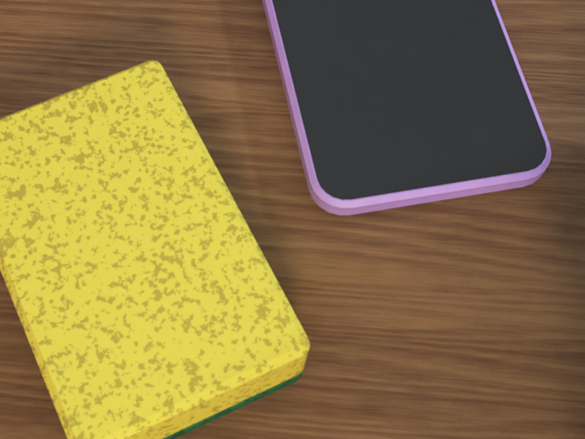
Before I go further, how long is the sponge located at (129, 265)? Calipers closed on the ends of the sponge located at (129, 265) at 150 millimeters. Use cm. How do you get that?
Actual size = 15.0 cm (as stated)
So the length is 15.0 cm.
